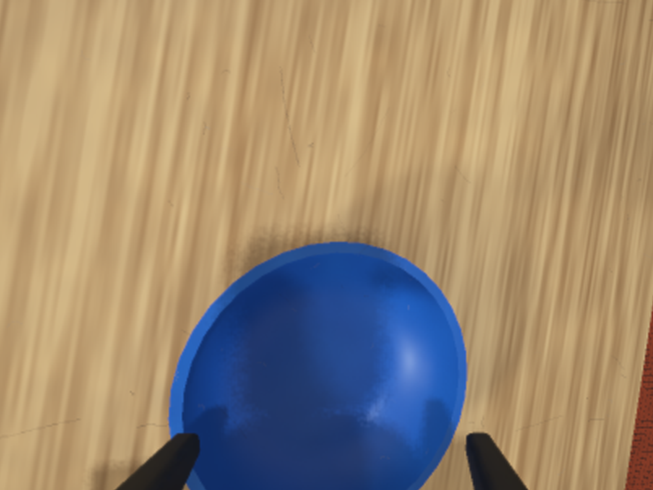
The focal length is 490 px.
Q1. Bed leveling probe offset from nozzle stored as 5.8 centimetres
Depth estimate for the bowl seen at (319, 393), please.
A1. 15.7 centimetres

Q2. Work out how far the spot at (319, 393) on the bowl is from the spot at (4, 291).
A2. 8.9 centimetres

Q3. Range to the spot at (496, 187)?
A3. 17.3 centimetres

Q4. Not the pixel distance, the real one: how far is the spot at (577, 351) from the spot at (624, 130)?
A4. 9.4 centimetres

